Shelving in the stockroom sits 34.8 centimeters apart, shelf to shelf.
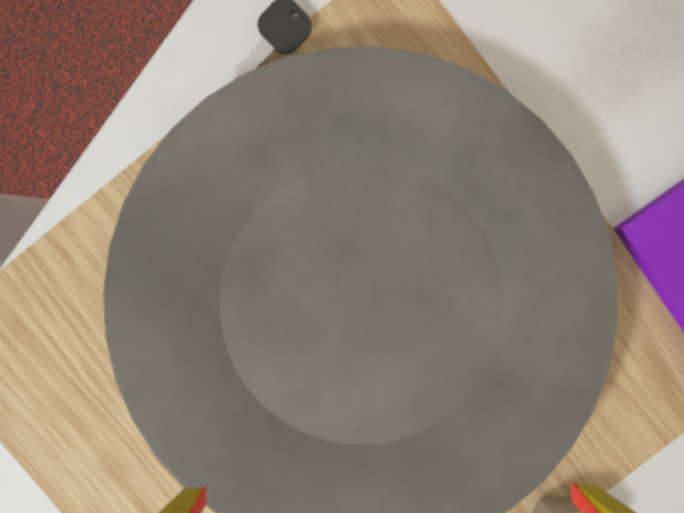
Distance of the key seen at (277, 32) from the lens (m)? 0.256 m
